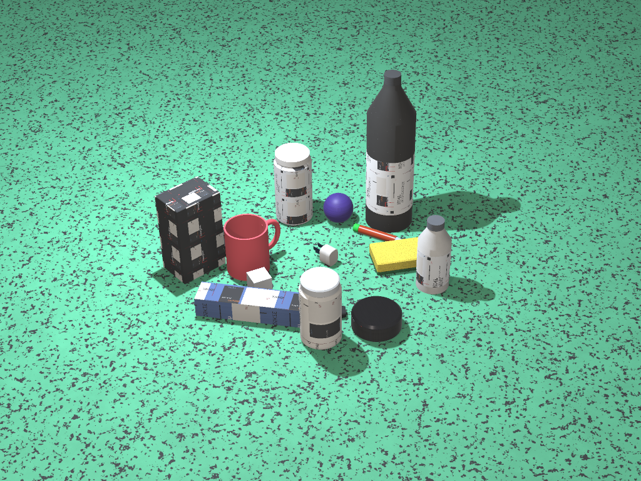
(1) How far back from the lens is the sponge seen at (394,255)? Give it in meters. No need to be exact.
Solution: 2 m
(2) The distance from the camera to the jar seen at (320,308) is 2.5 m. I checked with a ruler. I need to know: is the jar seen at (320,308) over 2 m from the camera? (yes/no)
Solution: yes
